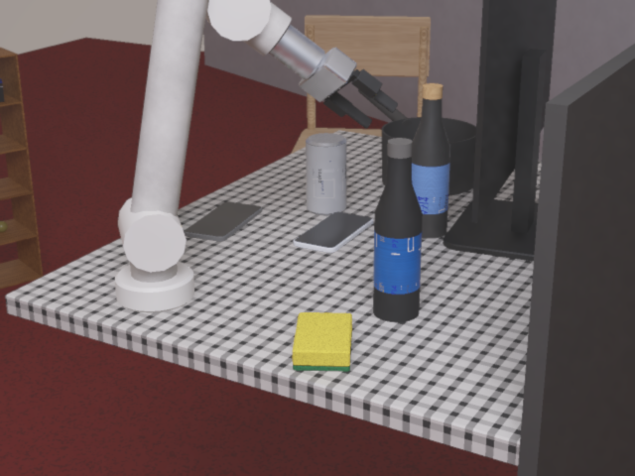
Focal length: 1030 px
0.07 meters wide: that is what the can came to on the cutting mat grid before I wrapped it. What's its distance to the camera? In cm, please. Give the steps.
Actual size ≈ 7.0 cm (from the question)
Endpoints: (306, 174), (345, 174)
Size in the image = 345 - 306 = 39 px
Depth = focal length * actual size / size in the image = 1030 * 7.0 / 39 = 184.9 cm
